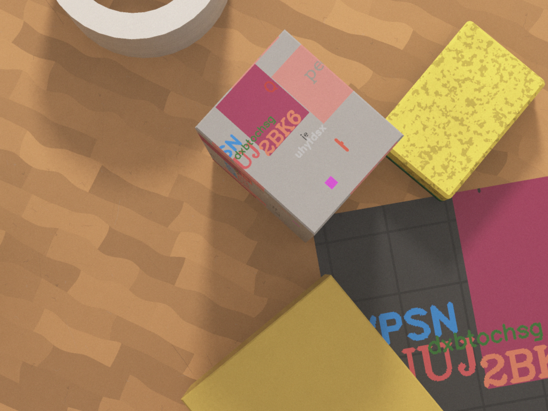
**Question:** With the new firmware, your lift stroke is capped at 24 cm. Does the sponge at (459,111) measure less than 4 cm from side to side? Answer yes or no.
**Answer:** No

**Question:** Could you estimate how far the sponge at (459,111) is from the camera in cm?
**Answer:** Around 55.3 cm

